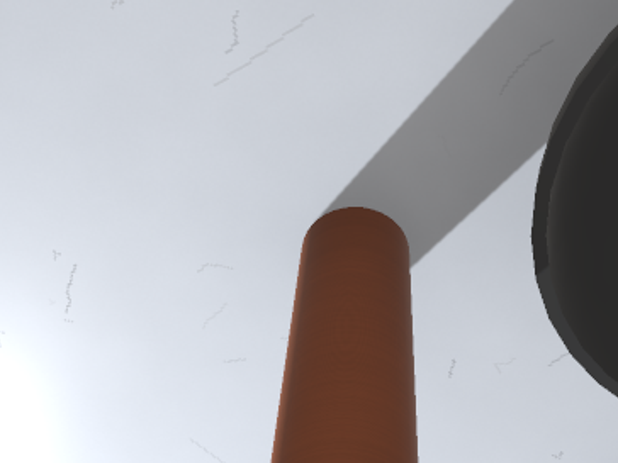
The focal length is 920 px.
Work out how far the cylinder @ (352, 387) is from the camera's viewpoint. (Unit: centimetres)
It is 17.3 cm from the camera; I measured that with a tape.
17.3 cm.

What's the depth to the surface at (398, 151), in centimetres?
About 22 cm.

